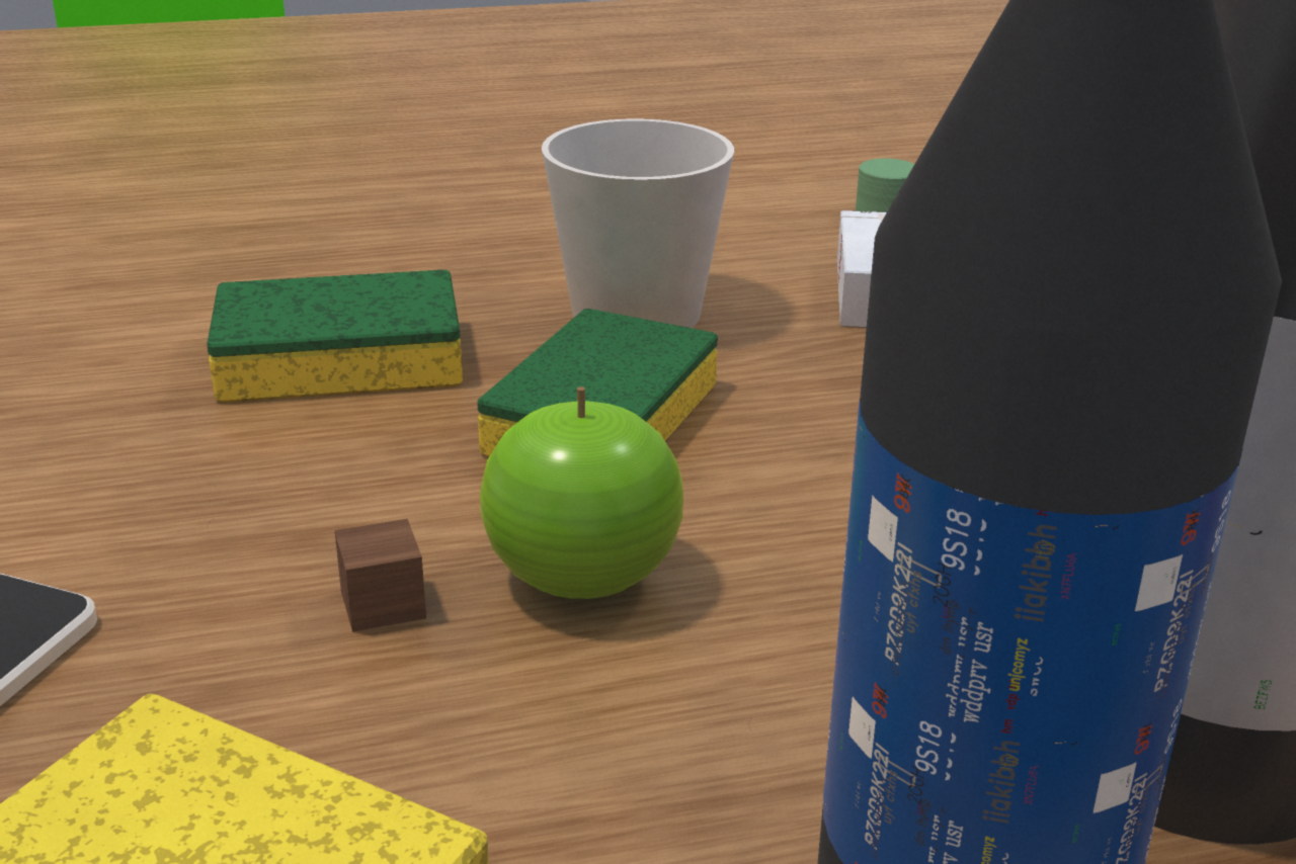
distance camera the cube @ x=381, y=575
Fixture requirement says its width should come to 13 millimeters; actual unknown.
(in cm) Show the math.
Actual span ≈ 2.6 cm
Endpoints: (340, 581), (422, 568)
Span in pixels = sqrt((422 - 340)^2 + (581 - 568)^2) = 83 px
Focal length ≈ 1490 px
Depth = focal length * actual span / span in pixels = 1490 * 2.6 / 83 = 46.7 cm
